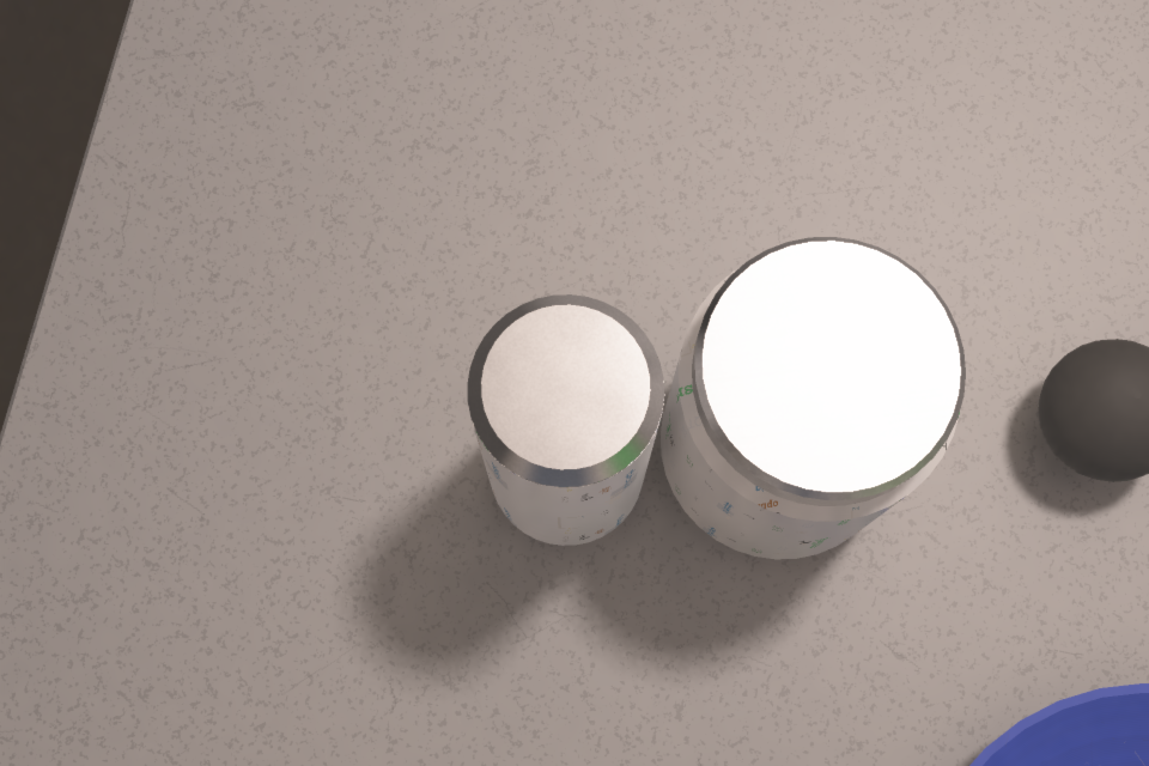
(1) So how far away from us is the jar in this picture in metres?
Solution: Somewhere near 0.436 m.
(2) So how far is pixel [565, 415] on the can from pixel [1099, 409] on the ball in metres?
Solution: About 0.195 m apart.
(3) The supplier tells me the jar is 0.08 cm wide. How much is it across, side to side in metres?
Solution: About 0.08 m, going by the photo. Is 0.08 cm a typo?
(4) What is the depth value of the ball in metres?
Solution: 0.512 m from the camera.
